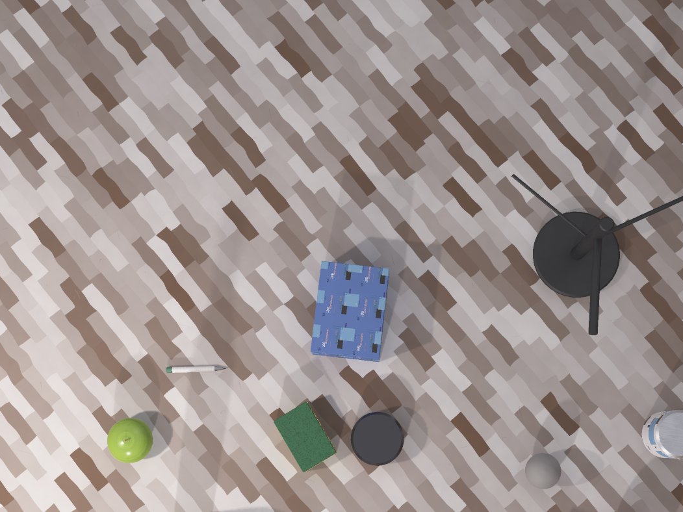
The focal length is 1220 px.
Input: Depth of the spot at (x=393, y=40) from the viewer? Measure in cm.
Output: 207 centimeters
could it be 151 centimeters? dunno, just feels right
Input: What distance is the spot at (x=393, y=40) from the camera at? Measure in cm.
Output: 207 centimeters
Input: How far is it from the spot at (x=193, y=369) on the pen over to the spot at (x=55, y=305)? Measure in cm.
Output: 25 centimeters
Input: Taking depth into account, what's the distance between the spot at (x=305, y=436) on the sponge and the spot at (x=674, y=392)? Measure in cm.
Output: 60 centimeters
